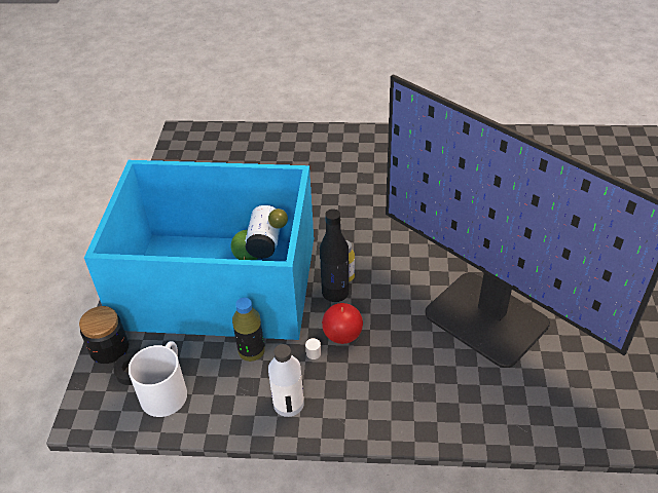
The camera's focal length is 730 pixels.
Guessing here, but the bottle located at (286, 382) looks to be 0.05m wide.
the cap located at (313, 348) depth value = 1.46m
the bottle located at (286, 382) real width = 0.06m
